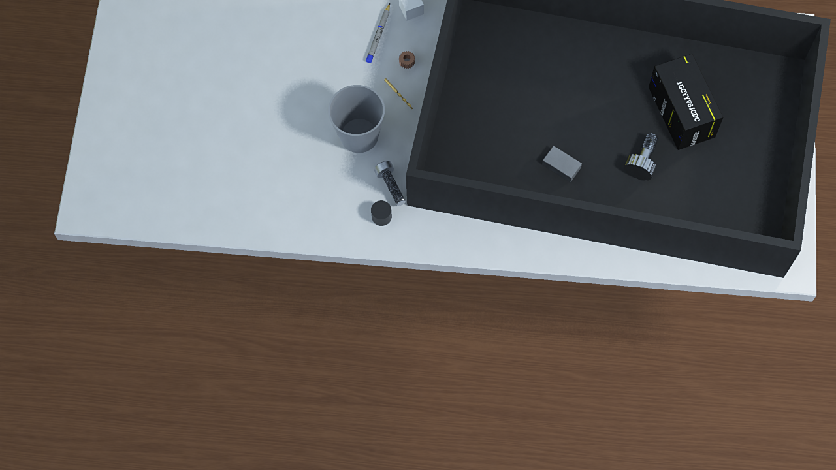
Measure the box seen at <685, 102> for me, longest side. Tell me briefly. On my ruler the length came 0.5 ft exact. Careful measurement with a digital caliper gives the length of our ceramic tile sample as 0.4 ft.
Based on your figure, 0.5 ft.
